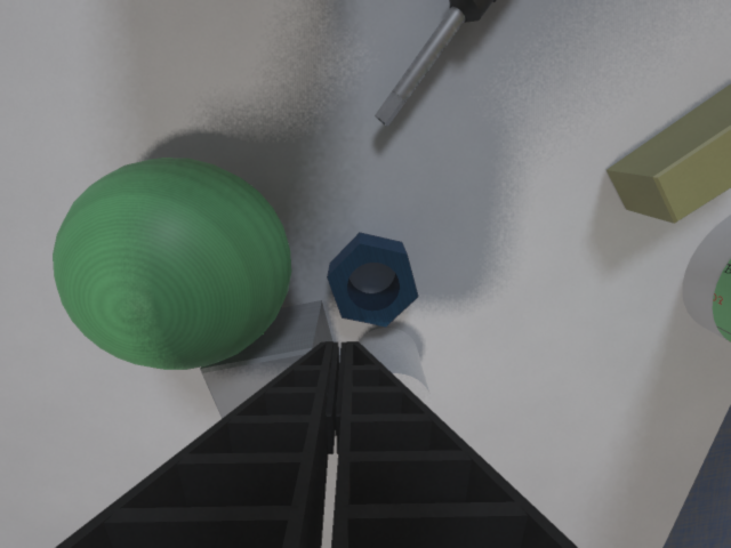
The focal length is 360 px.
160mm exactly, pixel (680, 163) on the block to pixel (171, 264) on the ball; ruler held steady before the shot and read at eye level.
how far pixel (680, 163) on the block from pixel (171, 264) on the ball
160mm
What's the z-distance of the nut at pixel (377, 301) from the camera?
156mm
